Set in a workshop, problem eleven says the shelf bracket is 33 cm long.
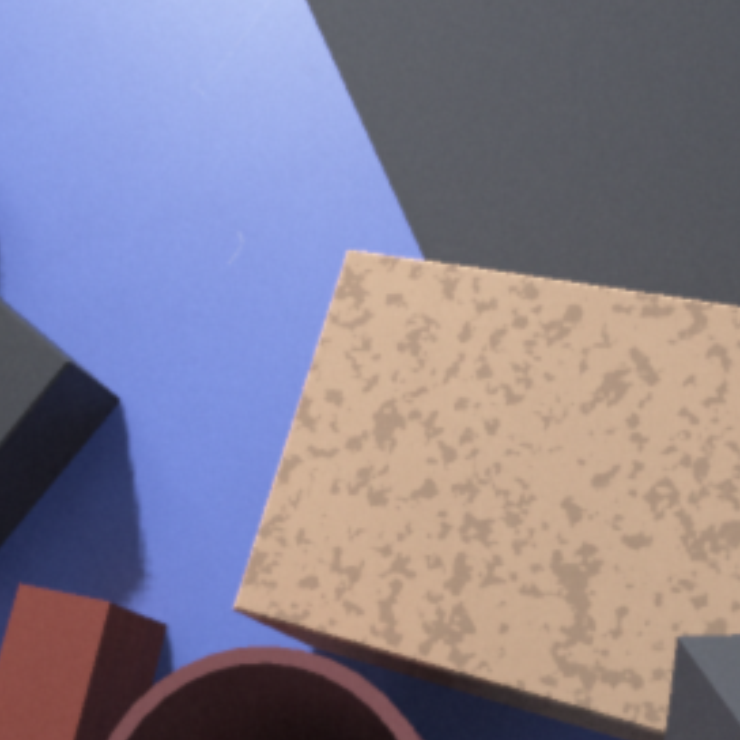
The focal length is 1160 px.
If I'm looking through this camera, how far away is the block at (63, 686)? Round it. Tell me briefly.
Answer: I'd estimate 26 cm.
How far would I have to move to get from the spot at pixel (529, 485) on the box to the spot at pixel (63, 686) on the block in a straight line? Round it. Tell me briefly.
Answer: Roughly 12 cm.
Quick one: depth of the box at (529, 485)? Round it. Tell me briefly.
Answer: Somewhere near 23 cm.
